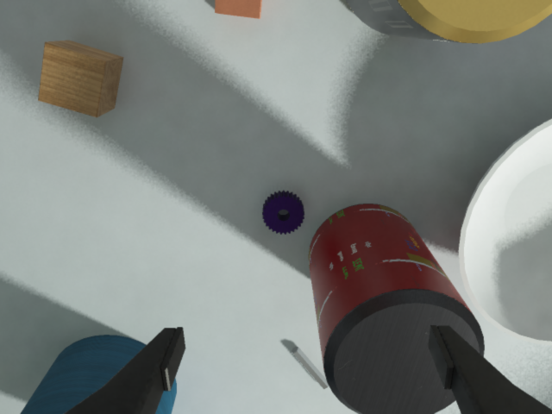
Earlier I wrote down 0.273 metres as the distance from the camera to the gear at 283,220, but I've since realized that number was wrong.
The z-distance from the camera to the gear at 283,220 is 0.287 metres.
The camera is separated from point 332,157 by 0.282 metres.
